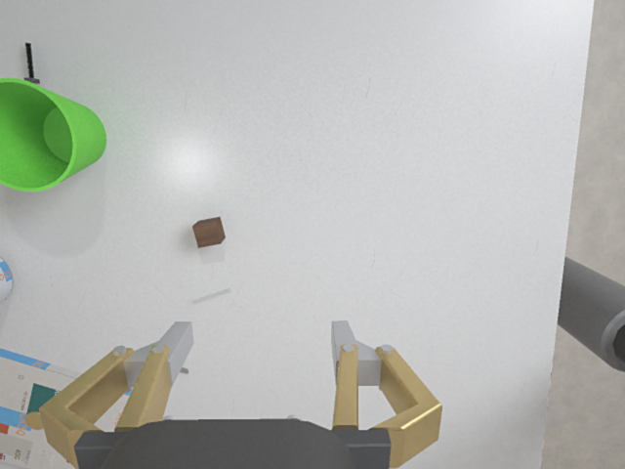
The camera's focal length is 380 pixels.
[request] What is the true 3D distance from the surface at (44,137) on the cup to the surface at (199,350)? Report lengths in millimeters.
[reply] 279 mm
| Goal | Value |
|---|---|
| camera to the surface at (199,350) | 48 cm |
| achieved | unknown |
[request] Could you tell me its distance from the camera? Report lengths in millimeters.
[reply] 449 mm
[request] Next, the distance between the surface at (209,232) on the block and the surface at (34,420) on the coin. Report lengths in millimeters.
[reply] 332 mm
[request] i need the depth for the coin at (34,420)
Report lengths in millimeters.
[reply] 457 mm
